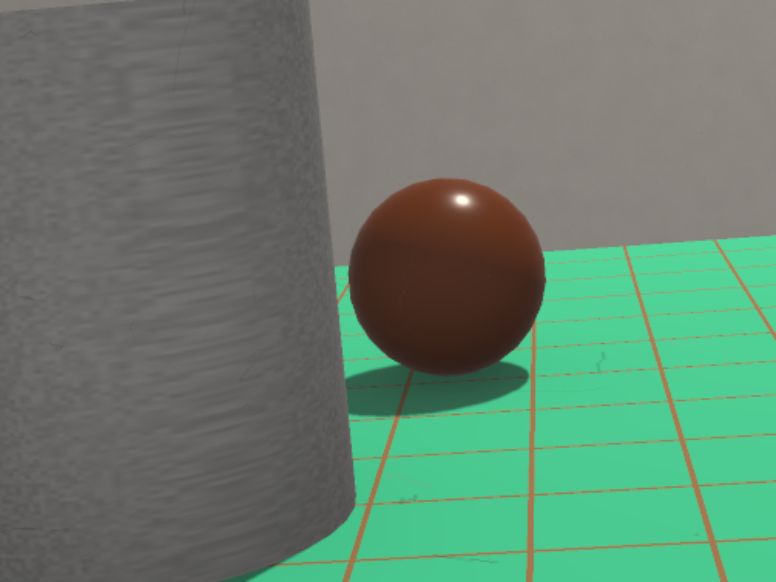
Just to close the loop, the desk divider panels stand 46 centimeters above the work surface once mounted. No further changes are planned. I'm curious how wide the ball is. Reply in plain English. Close to 4.1 centimeters.
